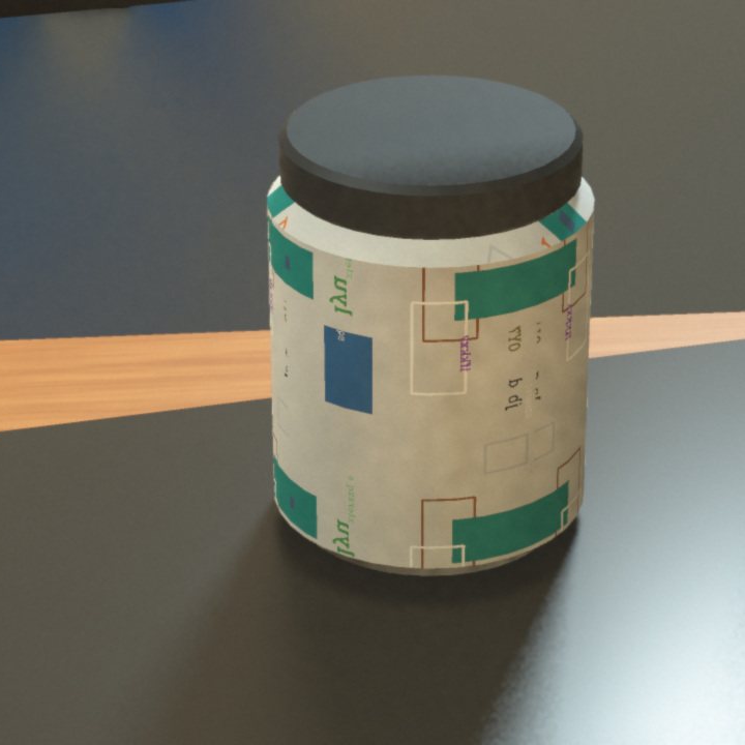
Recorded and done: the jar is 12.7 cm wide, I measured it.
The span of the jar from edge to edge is 12.7 cm.
